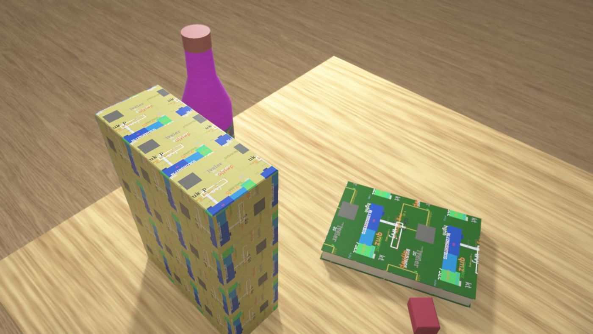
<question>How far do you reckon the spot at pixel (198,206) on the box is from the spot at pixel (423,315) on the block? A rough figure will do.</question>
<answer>29 cm</answer>
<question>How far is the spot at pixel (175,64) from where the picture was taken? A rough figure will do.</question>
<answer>228 cm</answer>
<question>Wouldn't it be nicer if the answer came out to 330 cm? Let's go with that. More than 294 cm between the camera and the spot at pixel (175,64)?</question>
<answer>no</answer>
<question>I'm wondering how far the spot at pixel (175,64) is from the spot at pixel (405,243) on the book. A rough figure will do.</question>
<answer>203 cm</answer>
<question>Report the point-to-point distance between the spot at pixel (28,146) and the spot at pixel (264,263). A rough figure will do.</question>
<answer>179 cm</answer>
